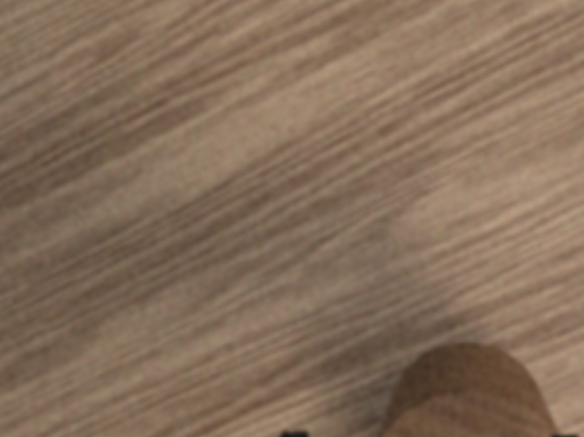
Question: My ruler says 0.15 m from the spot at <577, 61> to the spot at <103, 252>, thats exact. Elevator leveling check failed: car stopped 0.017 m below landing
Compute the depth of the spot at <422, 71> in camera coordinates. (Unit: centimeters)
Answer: 21

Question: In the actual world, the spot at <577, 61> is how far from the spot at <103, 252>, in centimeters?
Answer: 15

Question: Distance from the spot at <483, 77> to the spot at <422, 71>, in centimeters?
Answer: 1.7

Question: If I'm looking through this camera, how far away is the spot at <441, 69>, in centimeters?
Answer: 20.9

